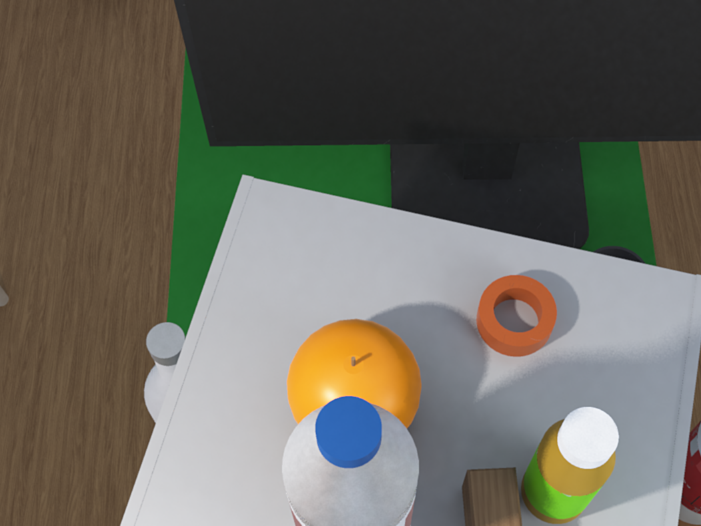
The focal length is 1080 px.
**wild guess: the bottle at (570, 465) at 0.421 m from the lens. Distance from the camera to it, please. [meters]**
0.58 m.

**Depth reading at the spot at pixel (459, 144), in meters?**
About 1.254 m from the camera.

